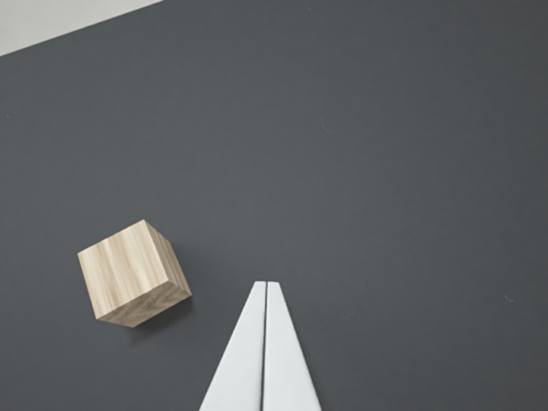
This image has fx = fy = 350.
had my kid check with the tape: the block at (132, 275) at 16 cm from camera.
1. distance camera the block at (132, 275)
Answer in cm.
Depth: 16 cm.
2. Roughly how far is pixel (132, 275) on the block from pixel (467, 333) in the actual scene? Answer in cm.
Straight line: 16.1 cm.
